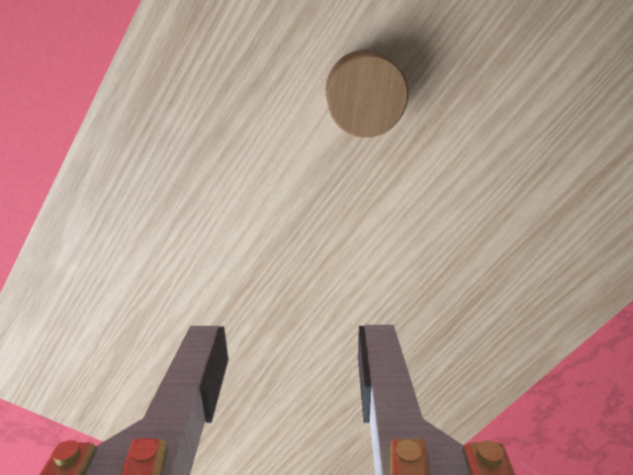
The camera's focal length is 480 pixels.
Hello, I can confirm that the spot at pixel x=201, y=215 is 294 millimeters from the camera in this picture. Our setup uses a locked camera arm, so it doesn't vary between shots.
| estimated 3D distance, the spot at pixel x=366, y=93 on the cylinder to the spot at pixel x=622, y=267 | 213 millimeters |
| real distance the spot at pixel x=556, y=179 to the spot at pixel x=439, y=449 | 234 millimeters |
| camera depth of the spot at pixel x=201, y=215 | 294 millimeters |
